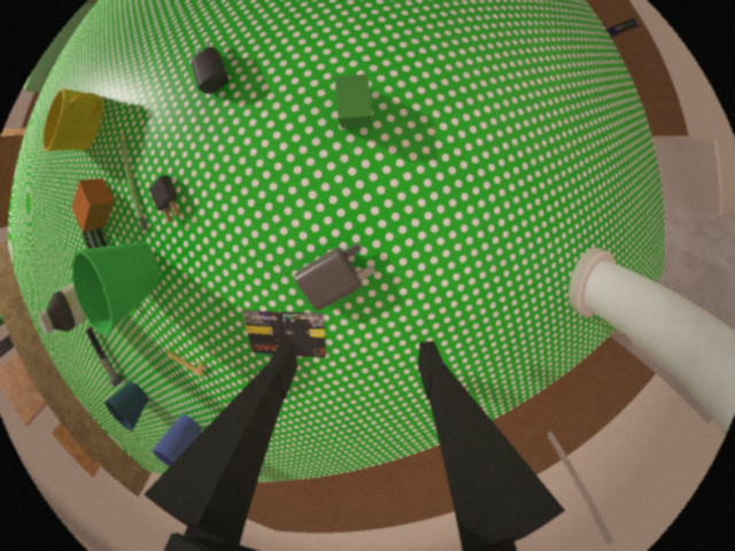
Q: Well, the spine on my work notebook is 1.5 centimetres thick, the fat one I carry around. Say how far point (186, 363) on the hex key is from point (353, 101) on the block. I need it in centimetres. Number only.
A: 35.2
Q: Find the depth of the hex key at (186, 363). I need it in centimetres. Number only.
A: 24.9
